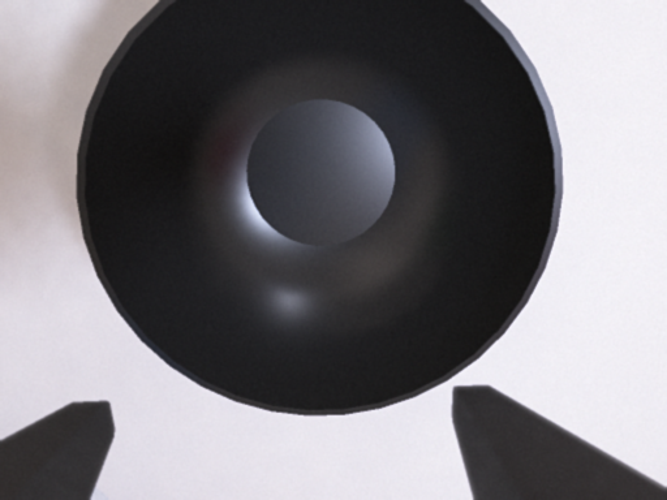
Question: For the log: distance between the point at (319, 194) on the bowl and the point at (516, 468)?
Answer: 20.2 centimeters

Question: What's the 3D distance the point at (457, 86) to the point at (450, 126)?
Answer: 2.1 centimeters

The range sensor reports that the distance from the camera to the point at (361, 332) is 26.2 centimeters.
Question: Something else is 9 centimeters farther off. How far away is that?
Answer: 35.2 centimeters

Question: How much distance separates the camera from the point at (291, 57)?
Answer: 23.7 centimeters

